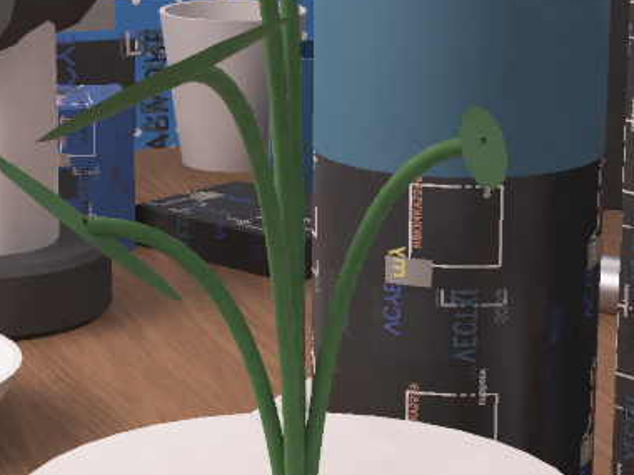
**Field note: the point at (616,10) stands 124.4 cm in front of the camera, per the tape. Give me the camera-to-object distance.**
124.4 cm

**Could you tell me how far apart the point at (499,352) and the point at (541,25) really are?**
About 9.6 cm

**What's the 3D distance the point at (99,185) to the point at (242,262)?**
About 8.9 cm

